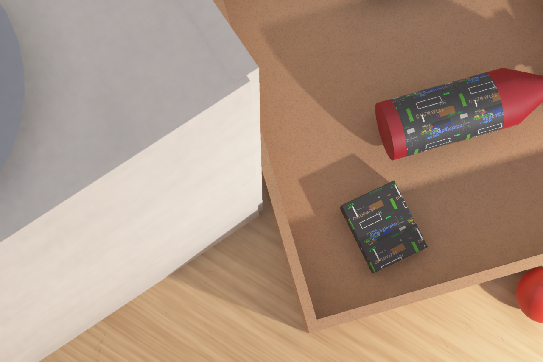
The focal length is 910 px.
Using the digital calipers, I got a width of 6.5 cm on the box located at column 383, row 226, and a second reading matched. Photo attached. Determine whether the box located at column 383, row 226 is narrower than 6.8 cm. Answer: Yes.
